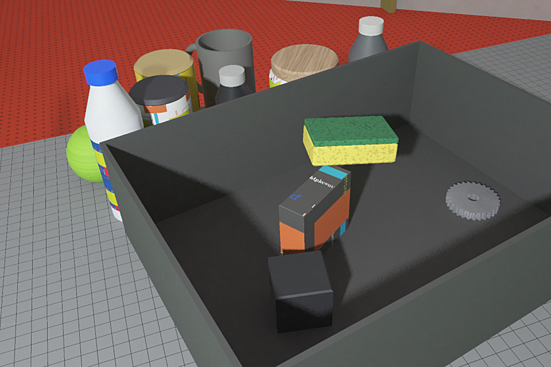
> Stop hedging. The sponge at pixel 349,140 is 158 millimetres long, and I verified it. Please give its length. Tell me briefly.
158 millimetres.
